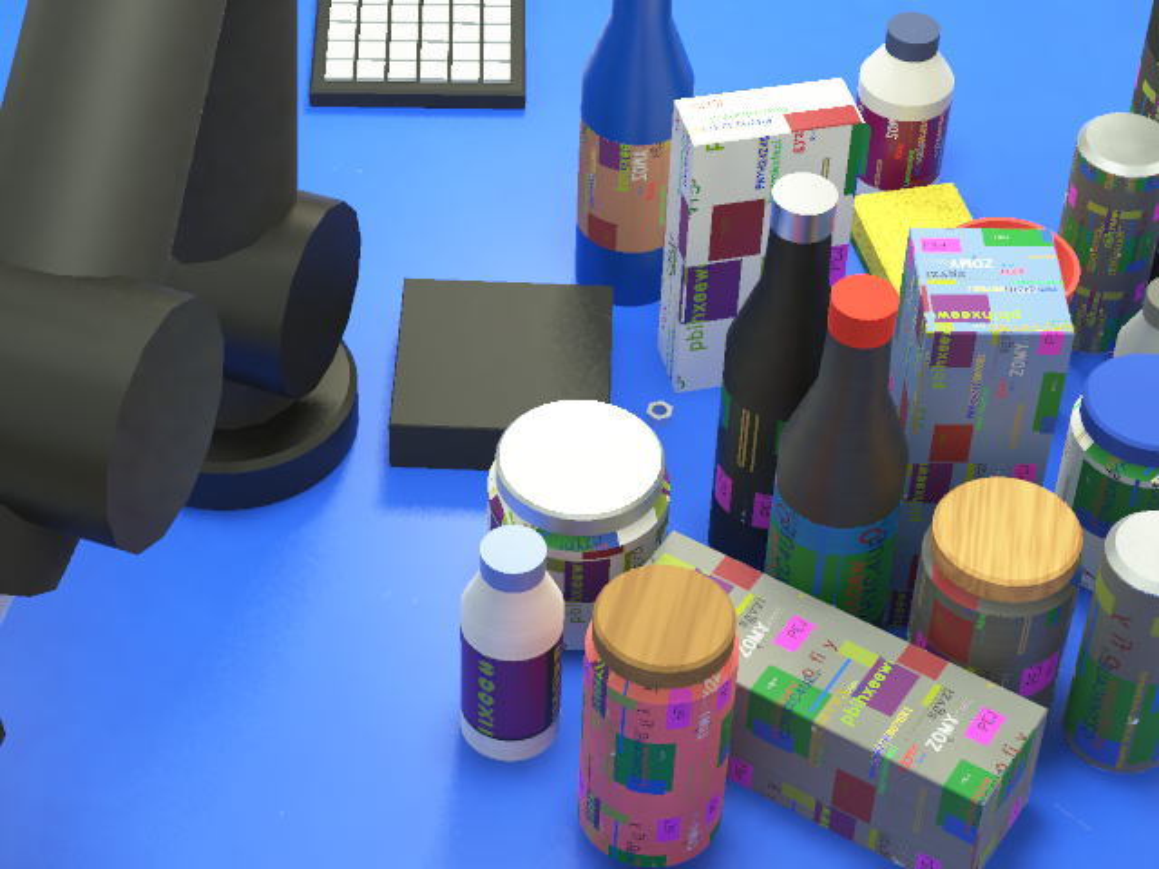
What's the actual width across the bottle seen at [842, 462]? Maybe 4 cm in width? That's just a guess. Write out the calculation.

Depth ~ 125.6 cm
Opposite edges: (781, 437), (908, 457)
Span in pixels = sqrt((908 - 781)**2 + (457 - 437)**2) = 129 px
Focal length ~ 2750 px
Actual span = depth * span in pixels / focal length = 125.6 * 129 / 2750 = 5.9 cm
